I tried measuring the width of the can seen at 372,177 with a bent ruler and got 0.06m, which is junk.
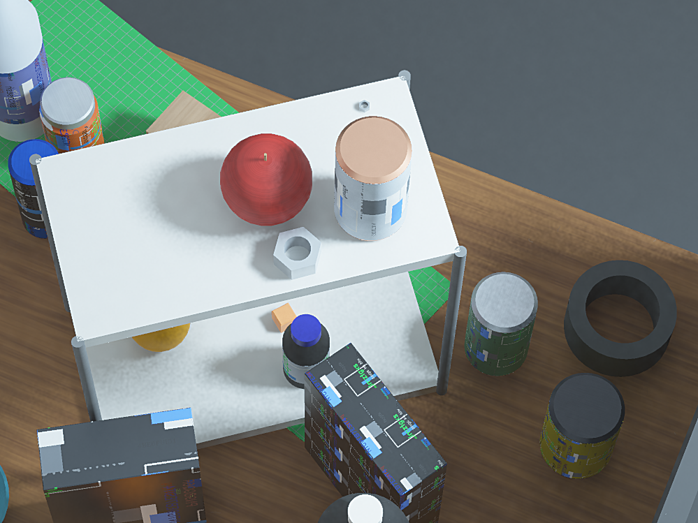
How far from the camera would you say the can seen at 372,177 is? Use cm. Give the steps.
Physical size ≈ 6.4 cm
Opposite edges: (334, 176), (408, 180)
Size in the image = √((408 - 334)² + (180 - 176)²) = 74 px
Focal length ≈ 2290 px
Depth = focal length · physical size / size in the image = 2290 · 6.4 / 74 = 198.1 cm
